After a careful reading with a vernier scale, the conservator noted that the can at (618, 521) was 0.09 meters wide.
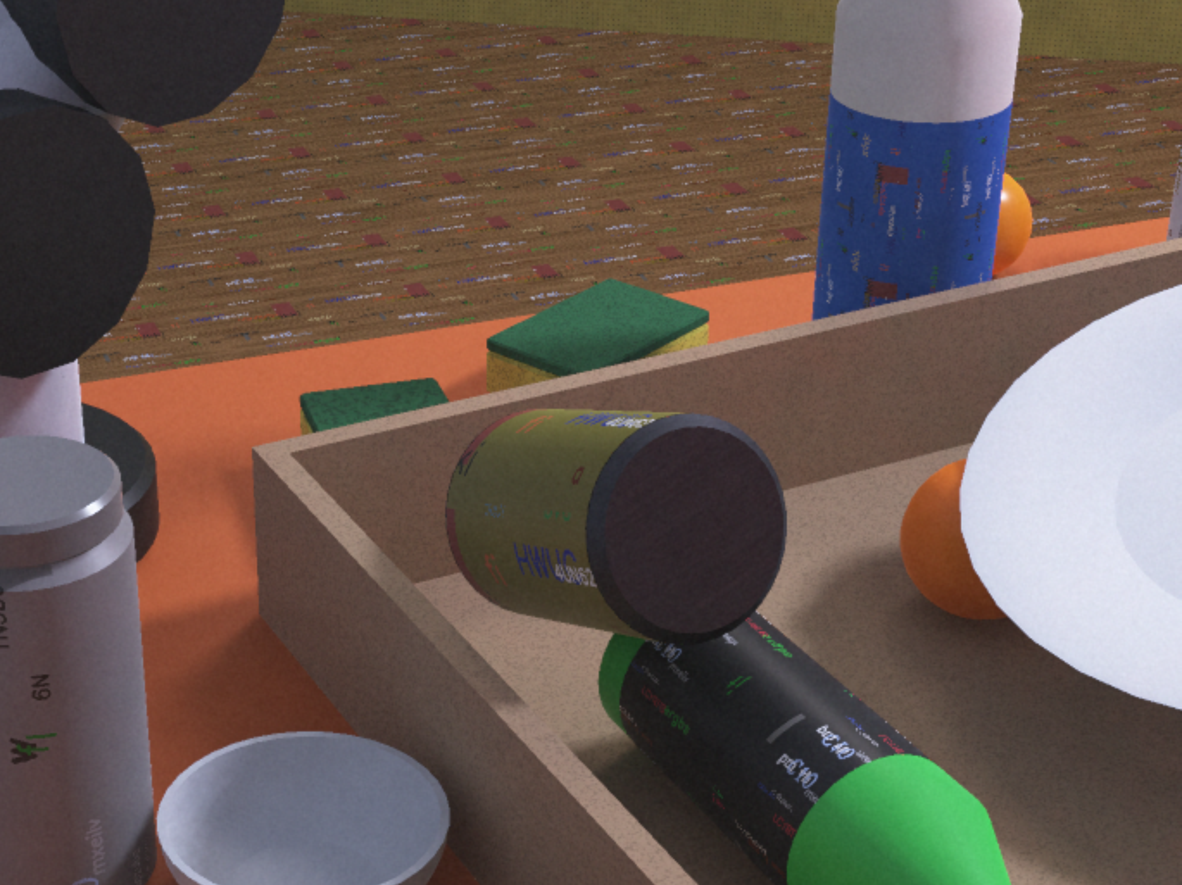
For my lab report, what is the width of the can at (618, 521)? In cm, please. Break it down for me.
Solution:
Actual size ≈ 9.0 cm (from the question)
So the width is 9.0 cm.
